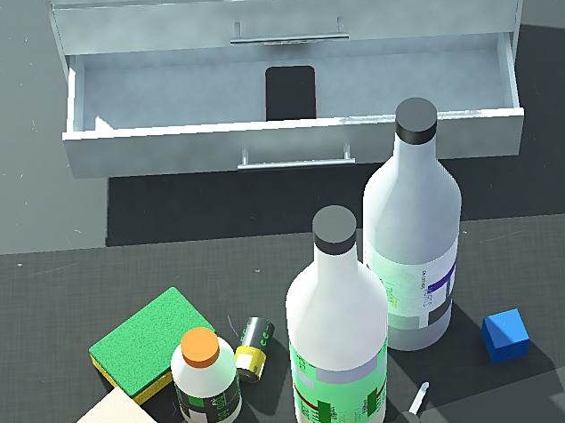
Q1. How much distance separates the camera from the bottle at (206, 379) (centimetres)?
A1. 126.6 centimetres

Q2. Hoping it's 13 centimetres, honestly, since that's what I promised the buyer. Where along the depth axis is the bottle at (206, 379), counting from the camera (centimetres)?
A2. 126.6 centimetres

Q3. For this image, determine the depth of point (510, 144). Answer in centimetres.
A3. 221.1 centimetres

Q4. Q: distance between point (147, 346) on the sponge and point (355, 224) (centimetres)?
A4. 33.1 centimetres

